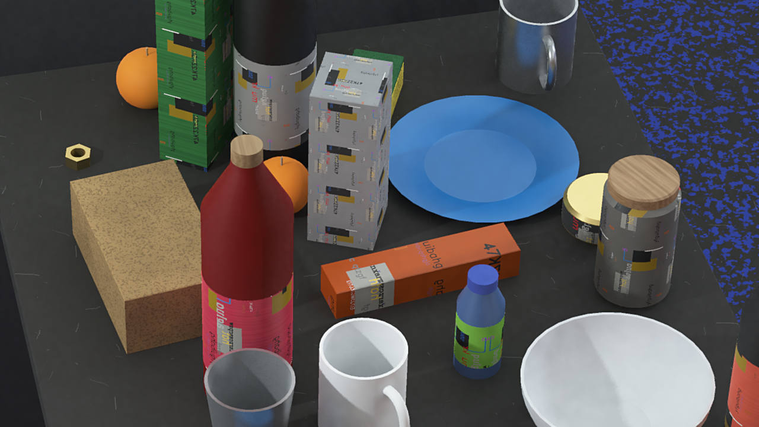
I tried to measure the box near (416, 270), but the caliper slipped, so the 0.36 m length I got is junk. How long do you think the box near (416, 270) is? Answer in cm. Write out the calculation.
Depth ≈ 295.5 cm
Edge pixels: (322, 293), (517, 246)
Size in pixels = sqrt((517 - 322)^2 + (293 - 246)^2) = 201 px
Focal length ≈ 2870 px
Real size = depth * size in pixels / focal length = 295.5 * 201 / 2870 = 20.7 cm
